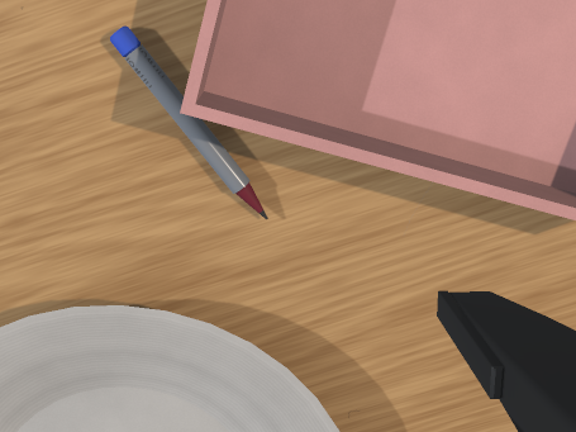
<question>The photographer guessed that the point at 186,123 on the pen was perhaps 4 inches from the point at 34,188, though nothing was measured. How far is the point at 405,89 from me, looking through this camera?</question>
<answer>The distance between the lens and the point at 405,89 is 12.4 inches.</answer>
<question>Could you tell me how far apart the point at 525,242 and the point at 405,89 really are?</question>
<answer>The straight-line distance between the point at 525,242 and the point at 405,89 is 3.8 inches.</answer>
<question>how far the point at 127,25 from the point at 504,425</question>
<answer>The direct distance between the point at 127,25 and the point at 504,425 works out to 10.6 inches.</answer>
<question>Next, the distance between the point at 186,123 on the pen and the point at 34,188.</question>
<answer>Between the point at 186,123 on the pen and the point at 34,188, the distance is 3.1 inches.</answer>
